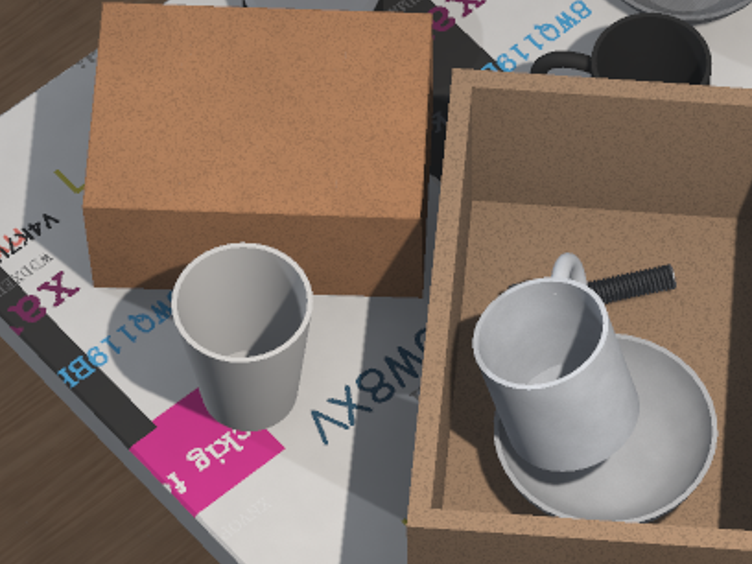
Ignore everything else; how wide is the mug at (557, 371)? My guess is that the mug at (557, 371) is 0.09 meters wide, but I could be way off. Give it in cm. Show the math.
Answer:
Distance from the camera ~ 236.3 cm
Edge pixels: (491, 396), (616, 343)
Apparent span = sqrt((616 - 491)**2 + (396 - 343)**2) = 136 px
Focal length ~ 4300 px
Actual span = distance from the camera * apparent span / focal length = 236.3 * 136 / 4300 = 7.5 cm
